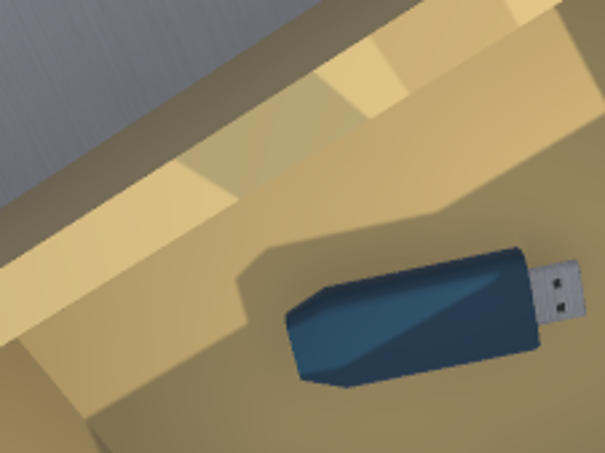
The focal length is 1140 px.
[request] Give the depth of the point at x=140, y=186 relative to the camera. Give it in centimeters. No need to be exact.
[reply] 11
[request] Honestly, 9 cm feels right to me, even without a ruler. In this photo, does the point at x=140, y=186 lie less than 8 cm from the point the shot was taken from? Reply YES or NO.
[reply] NO
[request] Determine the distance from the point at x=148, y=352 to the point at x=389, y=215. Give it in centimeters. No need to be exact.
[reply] 4
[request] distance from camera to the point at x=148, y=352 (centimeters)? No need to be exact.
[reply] 16
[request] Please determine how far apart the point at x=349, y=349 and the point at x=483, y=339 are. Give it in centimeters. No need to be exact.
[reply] 2
